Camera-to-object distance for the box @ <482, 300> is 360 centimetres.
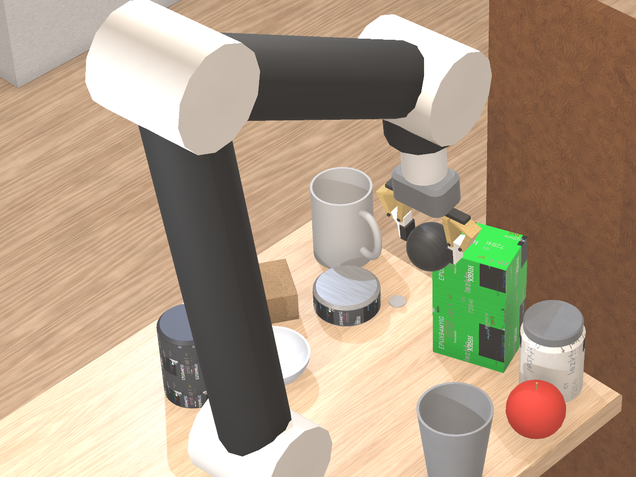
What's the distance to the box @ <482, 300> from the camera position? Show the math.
Depth = 360.0 cm (given)
No estimate is needed, so the answer is 360.0 cm.
